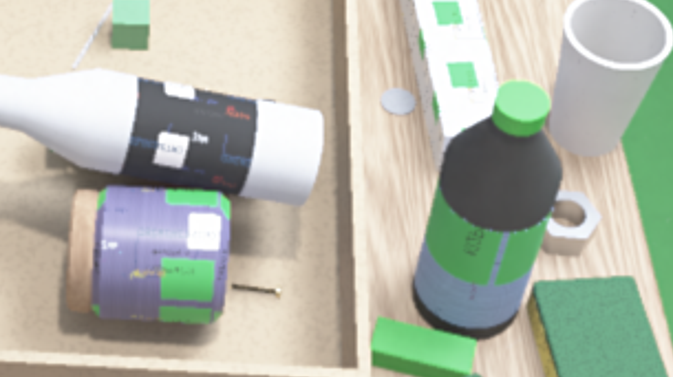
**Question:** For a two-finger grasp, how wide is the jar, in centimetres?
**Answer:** approx. 9.2cm

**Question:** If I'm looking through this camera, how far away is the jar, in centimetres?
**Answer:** approx. 95.5cm

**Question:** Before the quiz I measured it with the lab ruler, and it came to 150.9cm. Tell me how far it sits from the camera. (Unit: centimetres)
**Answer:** 150.9cm

